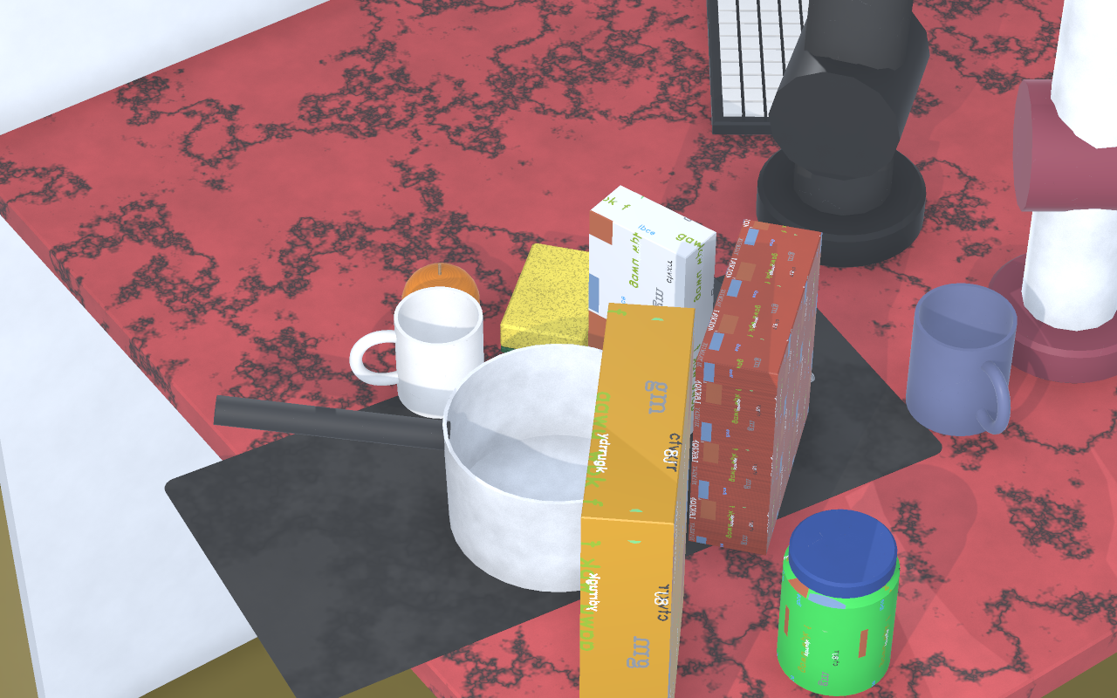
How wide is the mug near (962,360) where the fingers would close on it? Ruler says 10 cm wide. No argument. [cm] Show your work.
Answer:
Real size ≈ 10.0 cm (from the question)
Answer: 10.0 cm
